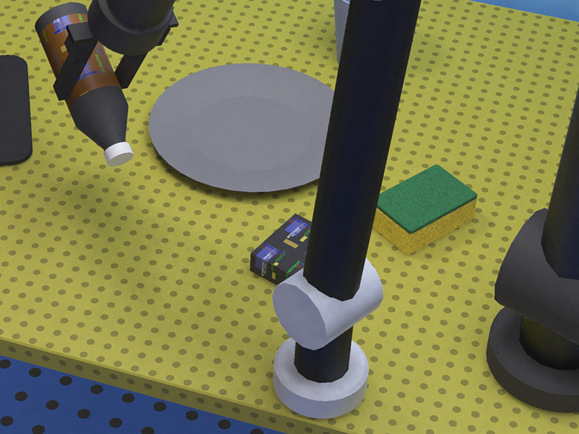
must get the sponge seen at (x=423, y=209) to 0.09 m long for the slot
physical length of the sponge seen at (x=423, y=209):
0.12 m
